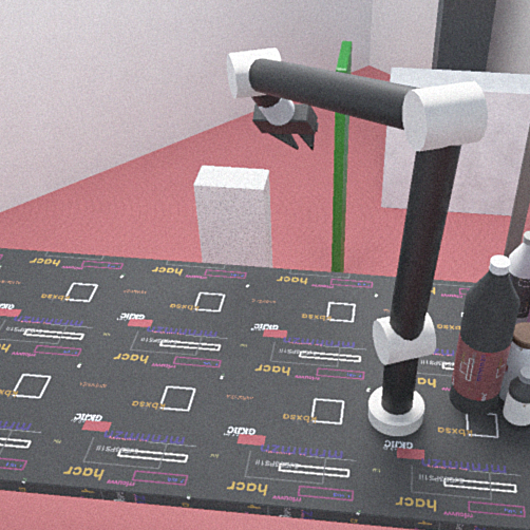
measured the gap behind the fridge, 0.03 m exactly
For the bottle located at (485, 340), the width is 0.08 m.
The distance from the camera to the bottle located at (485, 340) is 1.29 m.
